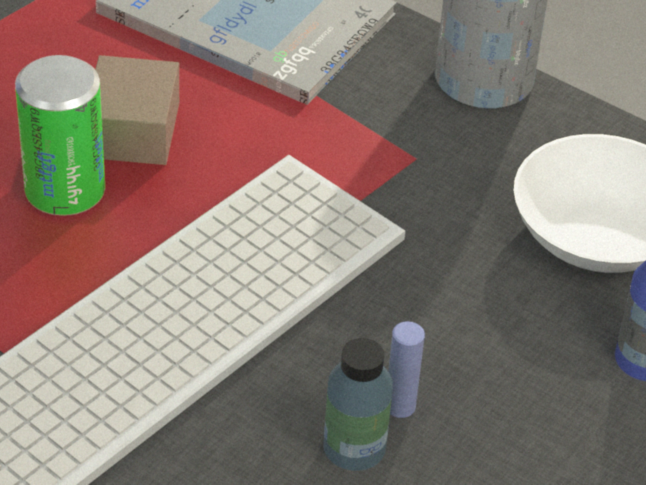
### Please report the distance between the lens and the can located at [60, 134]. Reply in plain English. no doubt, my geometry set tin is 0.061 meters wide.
Measured from the camera, the can located at [60, 134] is 1.47 meters away.

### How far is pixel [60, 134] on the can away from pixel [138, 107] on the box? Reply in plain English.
Pixel [60, 134] on the can and pixel [138, 107] on the box are 0.11 meters apart.

